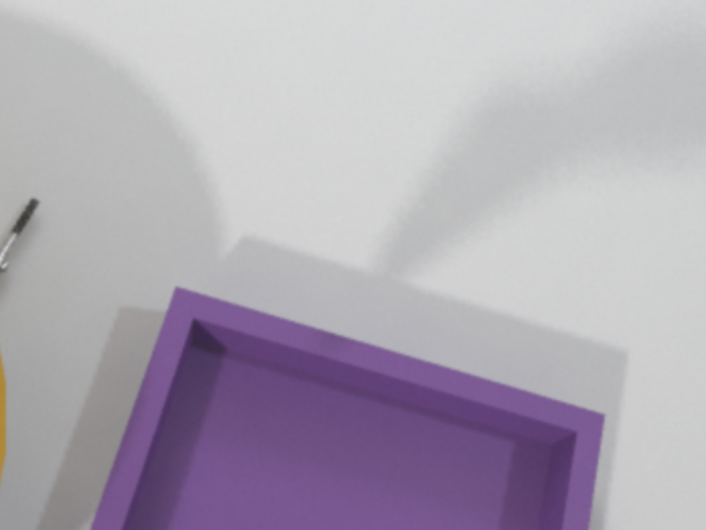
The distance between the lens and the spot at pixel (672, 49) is 13.4 in.
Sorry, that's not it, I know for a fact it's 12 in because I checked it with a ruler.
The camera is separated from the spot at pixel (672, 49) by 12 in.
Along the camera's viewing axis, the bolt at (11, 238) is 9.1 in out.
